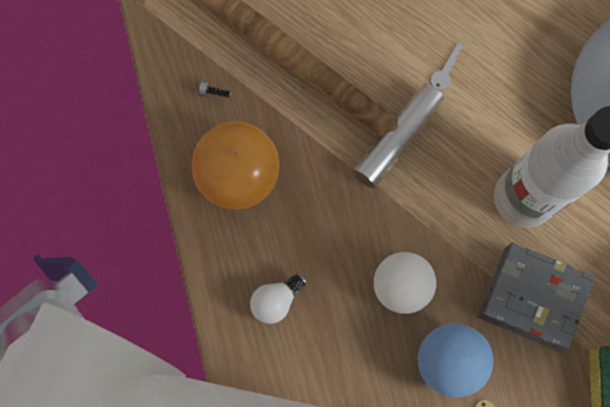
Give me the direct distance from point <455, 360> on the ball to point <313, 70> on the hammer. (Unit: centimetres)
30.7 cm
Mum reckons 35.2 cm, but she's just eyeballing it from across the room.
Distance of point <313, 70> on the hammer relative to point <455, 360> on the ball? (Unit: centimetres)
30.7 cm
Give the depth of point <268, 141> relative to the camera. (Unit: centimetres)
102.3 cm
